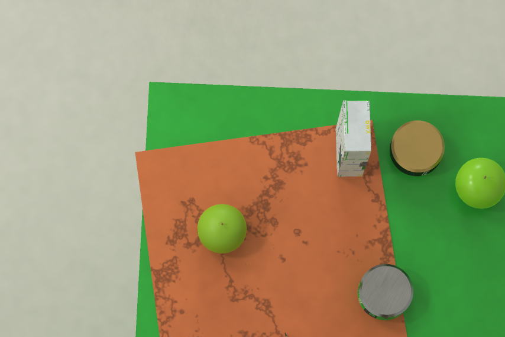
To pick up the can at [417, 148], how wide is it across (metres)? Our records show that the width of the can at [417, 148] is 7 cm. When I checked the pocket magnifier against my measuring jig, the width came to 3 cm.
0.07 m
